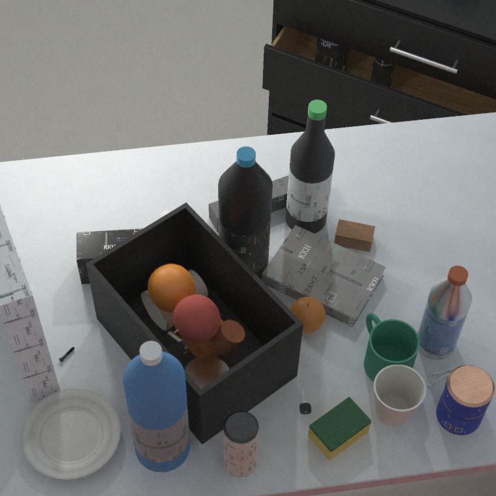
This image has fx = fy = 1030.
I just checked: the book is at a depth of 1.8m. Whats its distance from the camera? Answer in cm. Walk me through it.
Depth ≈ 180.0 cm (your figure)
No estimate is needed, so the answer is 180.0 cm.
